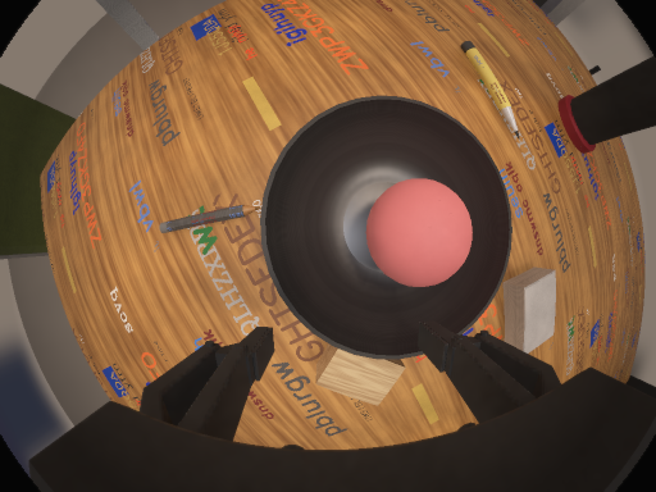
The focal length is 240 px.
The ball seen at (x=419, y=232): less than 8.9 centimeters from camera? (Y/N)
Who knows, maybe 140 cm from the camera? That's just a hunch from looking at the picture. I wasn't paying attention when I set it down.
N.
